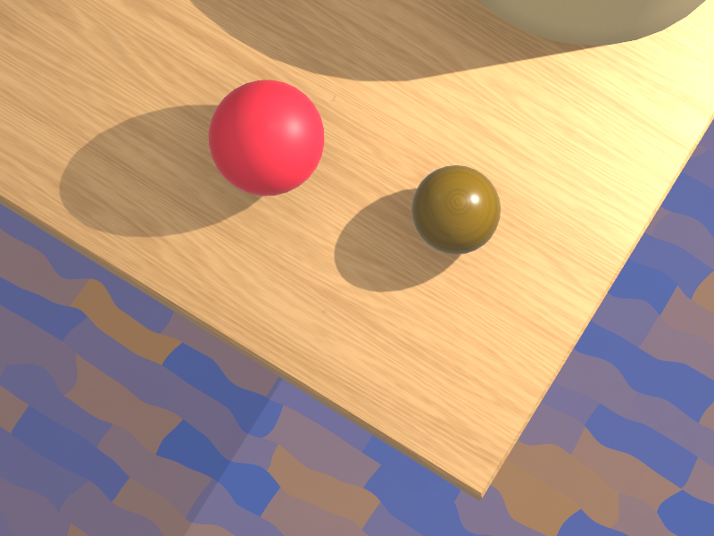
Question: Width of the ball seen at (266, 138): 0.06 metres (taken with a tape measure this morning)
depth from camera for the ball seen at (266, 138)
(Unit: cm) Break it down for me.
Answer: Real size = 6.0 cm (your figure)
Endpoints: (209, 137), (323, 137)
Apparent size = 323 - 209 = 114 px
Focal length ≈ 2450 px
Depth = focal length · real size / apparent size = 2450 · 6.0 / 114 = 128.9 cm
